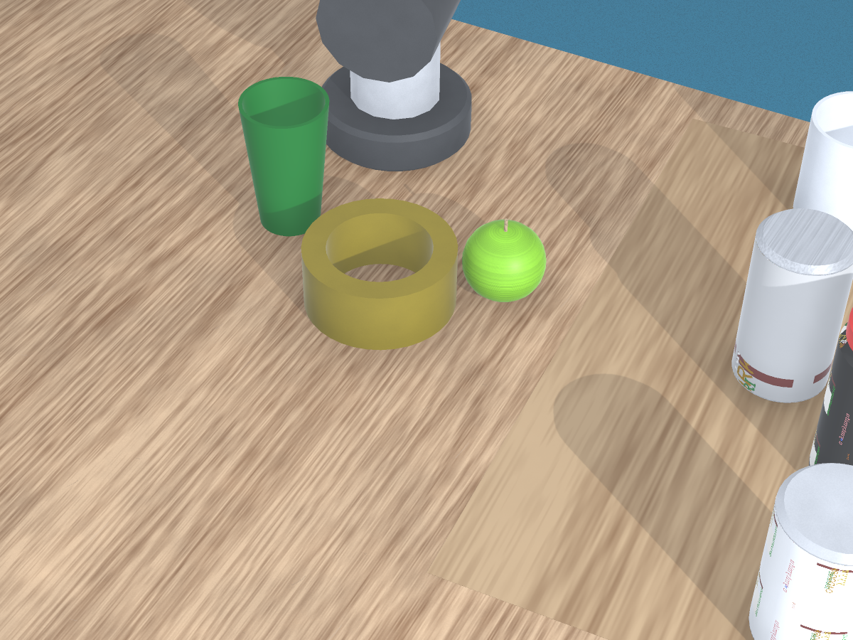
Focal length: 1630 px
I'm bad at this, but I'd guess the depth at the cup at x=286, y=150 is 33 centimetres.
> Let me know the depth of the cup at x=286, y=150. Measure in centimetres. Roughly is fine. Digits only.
117
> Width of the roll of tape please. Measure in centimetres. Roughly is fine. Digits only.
11
